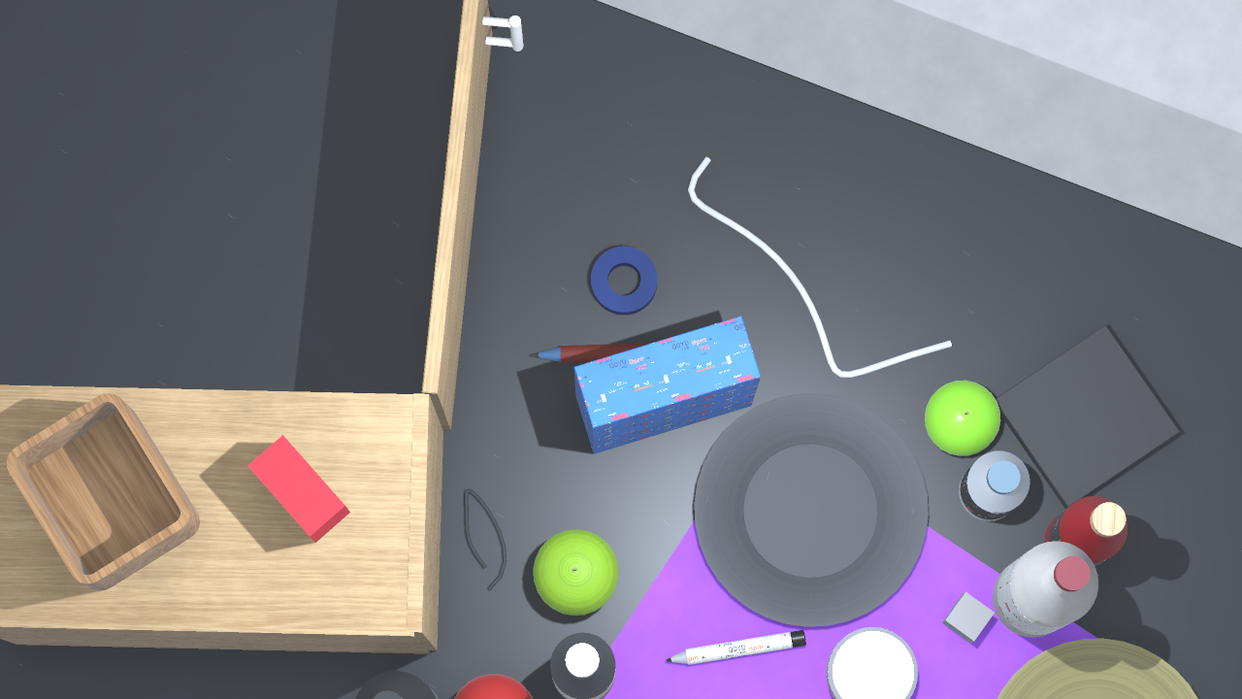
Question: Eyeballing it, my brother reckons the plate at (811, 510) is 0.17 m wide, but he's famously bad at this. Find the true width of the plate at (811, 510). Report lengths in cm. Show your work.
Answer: Depth ≈ 341.3 cm
Edges: (706, 457), (915, 561)
Size in pixels = √((915 − 706)² + (561 − 457)²) = 233 px
Focal length ≈ 3570 px
Physical size = depth × size in pixels ÷ focal length = 341.3 × 233 ÷ 3570 = 22.3 cm
